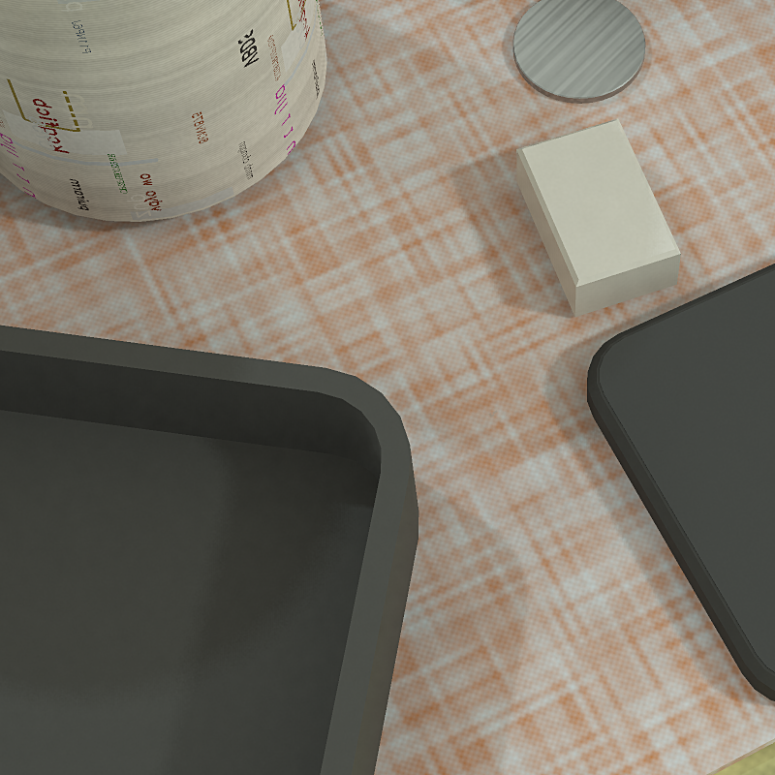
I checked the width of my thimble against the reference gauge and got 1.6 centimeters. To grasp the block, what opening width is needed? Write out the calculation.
Depth ≈ 34.7 cm
Opposite edges: (543, 239), (652, 193)
Apparent size = √((652 − 543)² + (239 − 193)²) = 118 px
Focal length ≈ 1970 px
Actual size = depth × apparent size / focal length = 34.7 × 118 / 1970 = 2.1 cm
